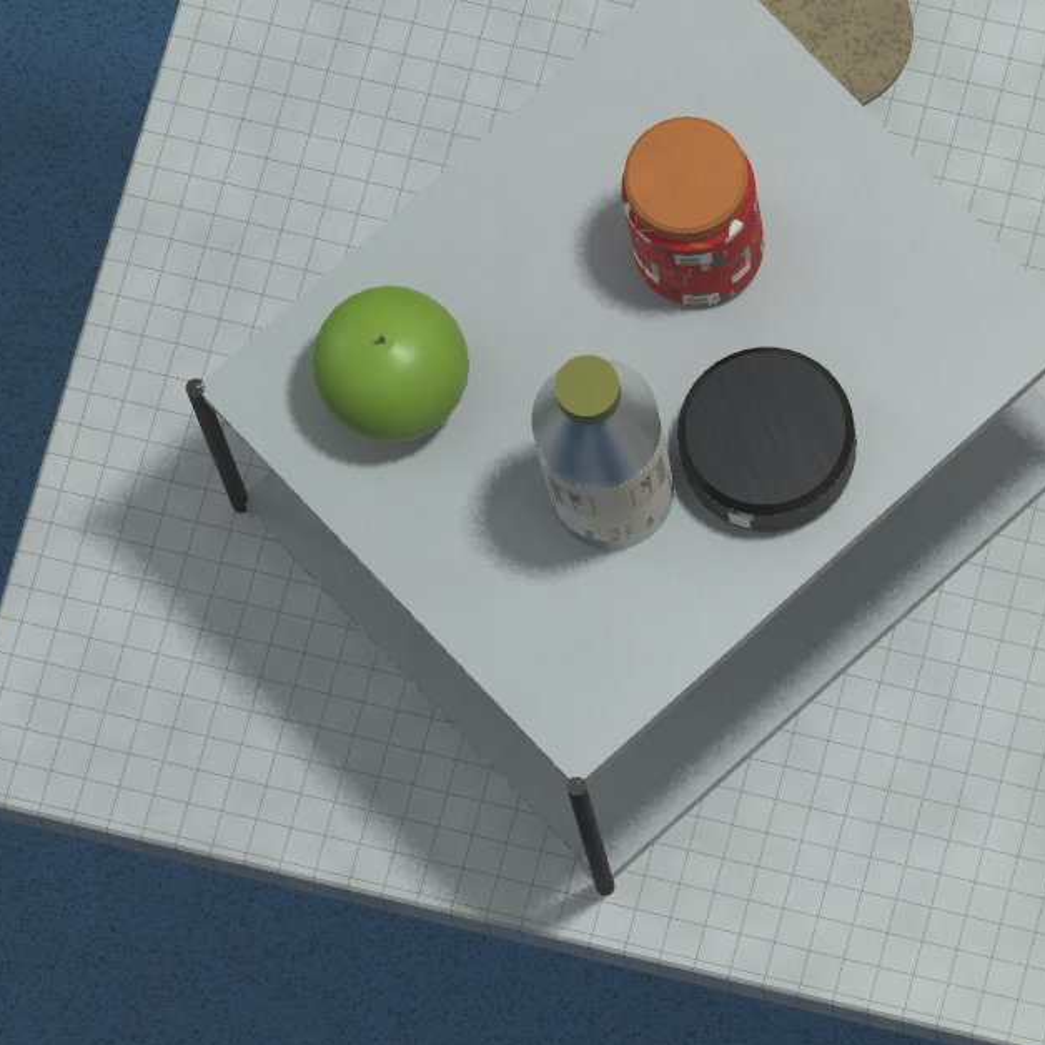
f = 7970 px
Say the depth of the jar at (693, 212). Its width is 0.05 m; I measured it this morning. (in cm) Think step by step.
Actual span = 5.0 cm, as given
Endpoints: (627, 224), (757, 198)
Apparent span = sqrt((757 - 627)^2 + (224 - 198)^2) = 133 px
Distance from the camera = focal length * actual span / apparent span = 7970 * 5.0 / 133 = 299.6 cm
